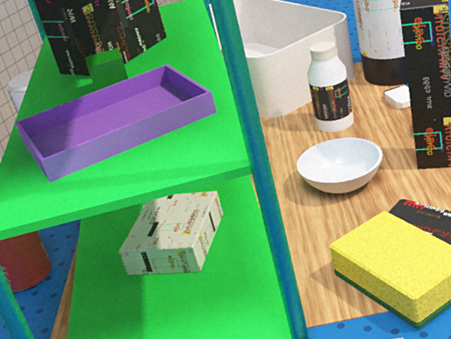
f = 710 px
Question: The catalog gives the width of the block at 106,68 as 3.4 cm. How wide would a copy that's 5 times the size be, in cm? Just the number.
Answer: 17

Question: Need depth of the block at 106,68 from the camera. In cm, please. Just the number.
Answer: 70.4

